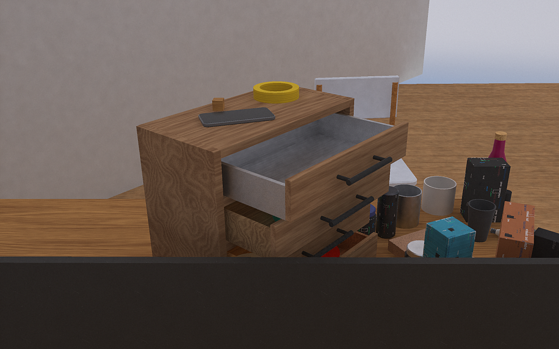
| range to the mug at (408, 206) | 1460 millimetres |
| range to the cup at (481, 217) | 1382 millimetres |
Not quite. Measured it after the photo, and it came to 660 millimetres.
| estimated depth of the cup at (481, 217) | 660 millimetres |
